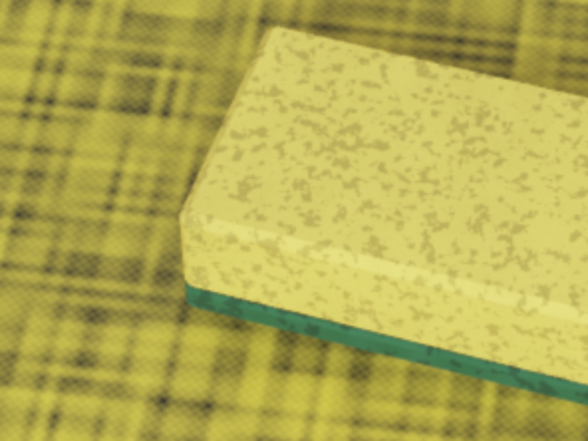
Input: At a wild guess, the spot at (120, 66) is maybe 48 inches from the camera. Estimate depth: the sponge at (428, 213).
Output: 27.1 inches
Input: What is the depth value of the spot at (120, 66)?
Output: 29.8 inches
